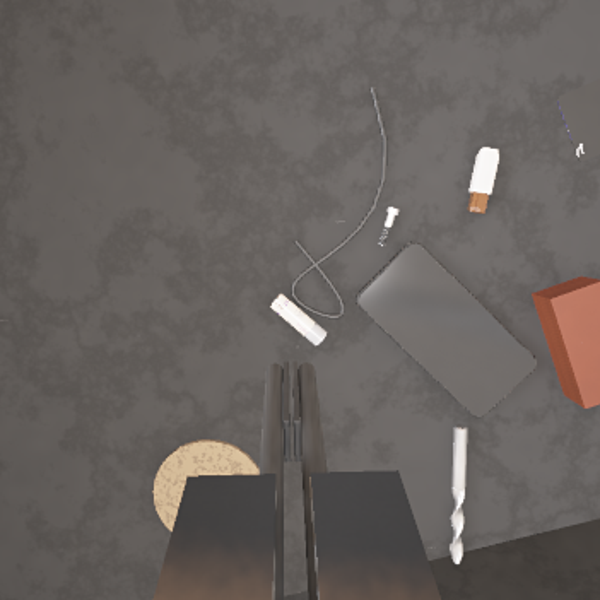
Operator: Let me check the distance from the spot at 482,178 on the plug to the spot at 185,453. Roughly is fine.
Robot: Approx. 33 cm.
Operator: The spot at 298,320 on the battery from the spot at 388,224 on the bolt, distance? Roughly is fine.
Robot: Approx. 10 cm.
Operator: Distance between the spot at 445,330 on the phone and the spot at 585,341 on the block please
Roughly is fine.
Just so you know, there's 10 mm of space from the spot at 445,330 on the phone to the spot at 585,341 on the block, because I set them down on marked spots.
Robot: That 10 mm doesn't fit this picture. I'd estimate 10 cm.
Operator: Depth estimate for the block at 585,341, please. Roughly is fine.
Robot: Approx. 36 cm.
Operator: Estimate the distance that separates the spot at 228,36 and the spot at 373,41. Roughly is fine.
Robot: Approx. 11 cm.
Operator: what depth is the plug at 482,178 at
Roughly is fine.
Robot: Approx. 36 cm.
